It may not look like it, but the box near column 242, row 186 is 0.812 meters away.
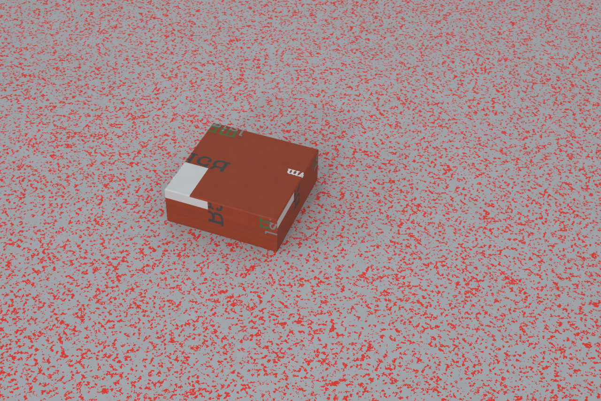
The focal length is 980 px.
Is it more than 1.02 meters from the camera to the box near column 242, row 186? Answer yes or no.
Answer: no
